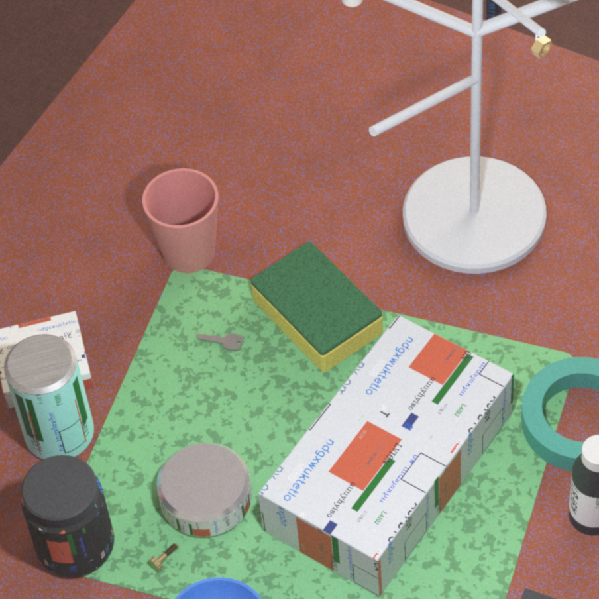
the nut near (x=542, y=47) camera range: 1.75 m
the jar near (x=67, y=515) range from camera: 1.81 m
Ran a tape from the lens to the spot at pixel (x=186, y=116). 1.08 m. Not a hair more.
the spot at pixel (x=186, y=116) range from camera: 1.08 m
